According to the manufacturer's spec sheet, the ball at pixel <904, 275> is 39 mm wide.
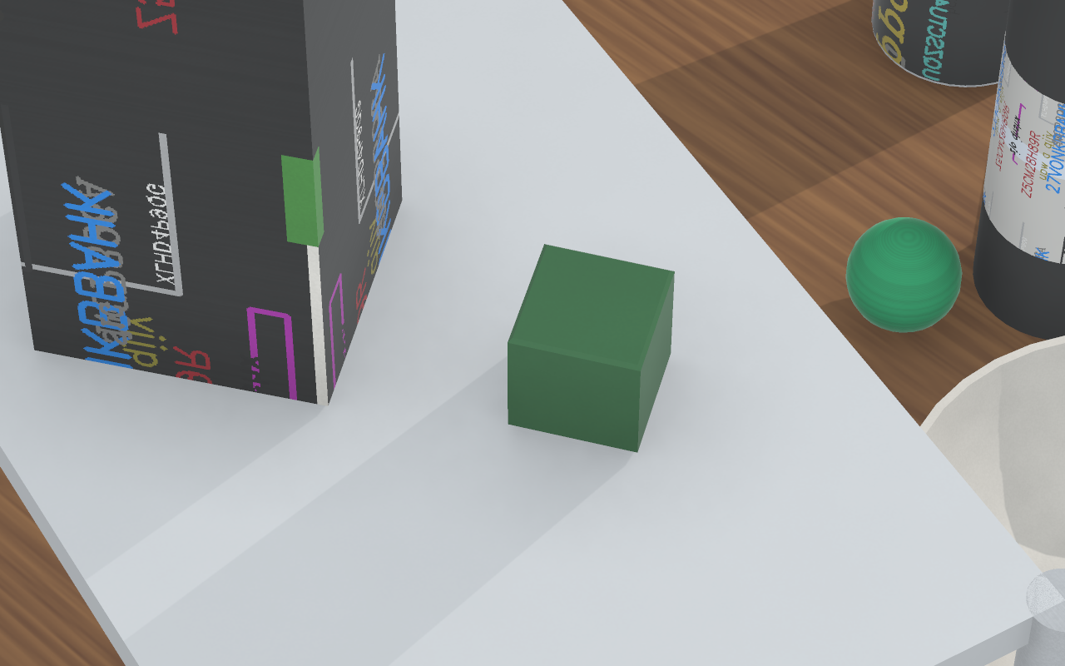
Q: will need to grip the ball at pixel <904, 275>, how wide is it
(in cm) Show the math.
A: Actual size = 3.9 cm, as given
Answer: 3.9 cm
